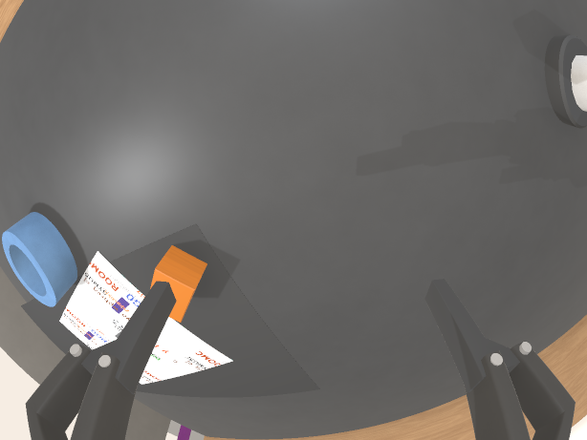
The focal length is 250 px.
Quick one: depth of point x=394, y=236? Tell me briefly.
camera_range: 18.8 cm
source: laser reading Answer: In camera coordinates, point x=394, y=236 has a depth of 18.8 cm.
